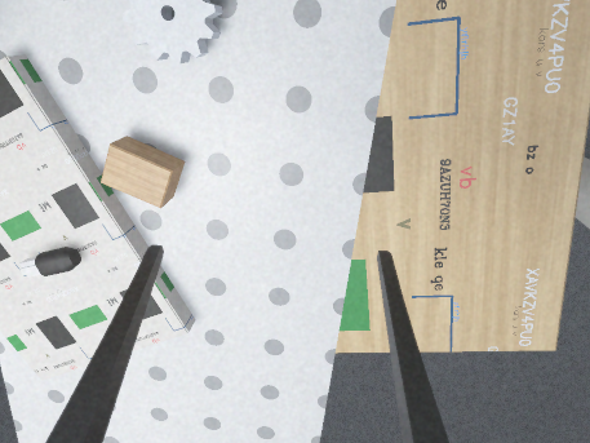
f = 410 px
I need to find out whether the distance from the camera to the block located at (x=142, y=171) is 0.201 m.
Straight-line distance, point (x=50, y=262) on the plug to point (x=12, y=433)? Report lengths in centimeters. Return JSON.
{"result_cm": 160.8}
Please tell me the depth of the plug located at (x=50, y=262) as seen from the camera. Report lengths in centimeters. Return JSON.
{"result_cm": 28.3}
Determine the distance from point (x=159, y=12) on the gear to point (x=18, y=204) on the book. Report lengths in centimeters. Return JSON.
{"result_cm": 16.6}
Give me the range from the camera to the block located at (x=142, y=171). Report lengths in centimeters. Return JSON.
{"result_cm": 25.4}
